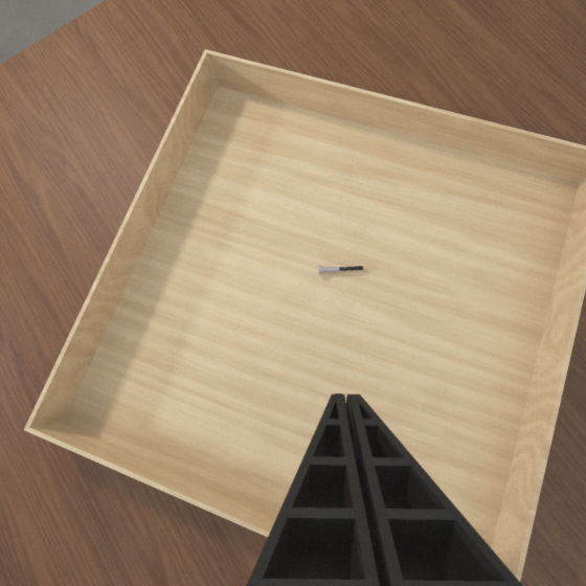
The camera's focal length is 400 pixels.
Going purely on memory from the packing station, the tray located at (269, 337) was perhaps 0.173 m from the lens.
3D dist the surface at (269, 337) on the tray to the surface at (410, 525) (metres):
0.152
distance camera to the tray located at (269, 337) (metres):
0.239
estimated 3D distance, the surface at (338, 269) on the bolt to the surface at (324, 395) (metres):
0.074
